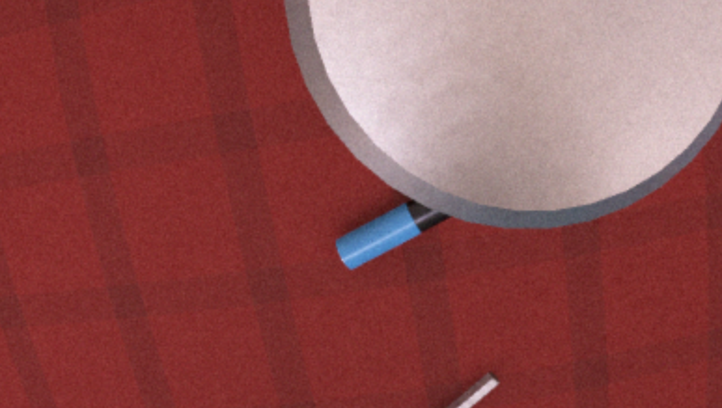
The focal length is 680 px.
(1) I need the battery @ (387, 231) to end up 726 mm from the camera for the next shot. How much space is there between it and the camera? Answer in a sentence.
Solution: Its depth is about 202 mm.
